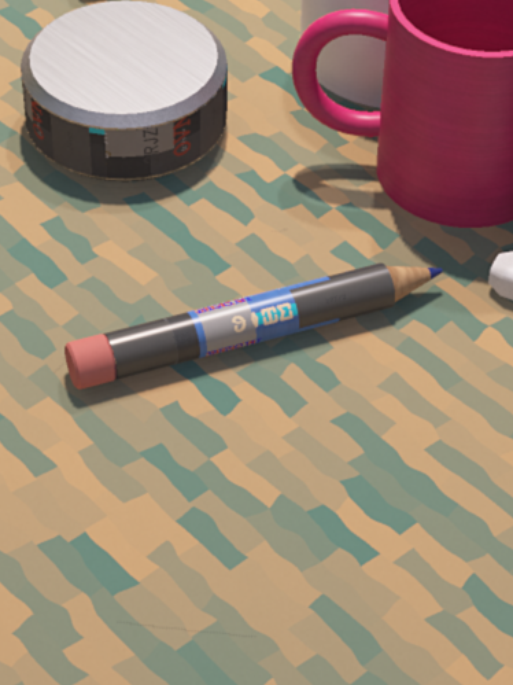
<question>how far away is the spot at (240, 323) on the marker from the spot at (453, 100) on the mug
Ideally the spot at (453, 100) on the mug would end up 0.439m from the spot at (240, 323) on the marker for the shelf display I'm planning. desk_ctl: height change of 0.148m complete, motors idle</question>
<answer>It's about 0.118m.</answer>
